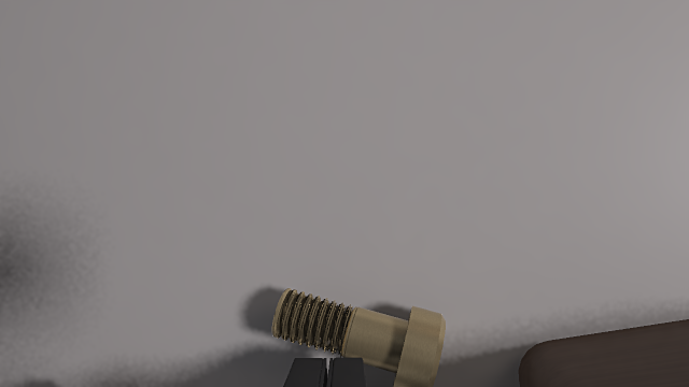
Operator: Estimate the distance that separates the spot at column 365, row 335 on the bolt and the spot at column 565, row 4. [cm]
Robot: Around 11.9 cm, point to point.
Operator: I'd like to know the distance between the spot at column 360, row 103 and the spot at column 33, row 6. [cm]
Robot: The distance is about 12.9 cm.
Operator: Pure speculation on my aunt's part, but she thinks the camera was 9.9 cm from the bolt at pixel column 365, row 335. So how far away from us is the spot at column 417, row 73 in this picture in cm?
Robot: Roughly 16.3 cm from the viewpoint.
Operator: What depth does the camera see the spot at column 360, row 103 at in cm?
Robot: The depth is 16.6 cm.
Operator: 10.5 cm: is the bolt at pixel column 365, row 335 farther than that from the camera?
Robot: yep
